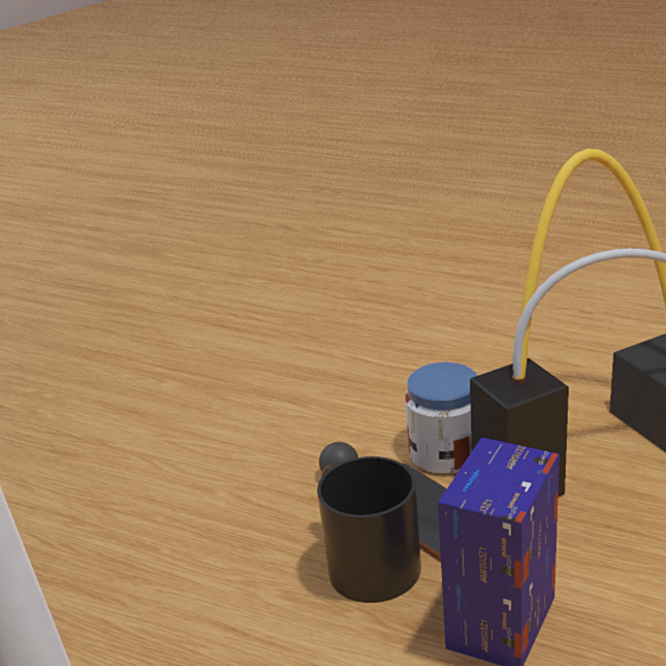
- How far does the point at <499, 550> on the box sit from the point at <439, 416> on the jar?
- 27.1 cm
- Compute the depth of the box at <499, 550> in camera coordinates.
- 72.6 cm
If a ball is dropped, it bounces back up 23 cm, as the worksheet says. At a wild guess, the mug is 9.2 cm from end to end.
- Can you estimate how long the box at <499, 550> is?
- 18.5 cm
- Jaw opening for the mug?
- 8.4 cm
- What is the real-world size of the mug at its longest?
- 13.3 cm
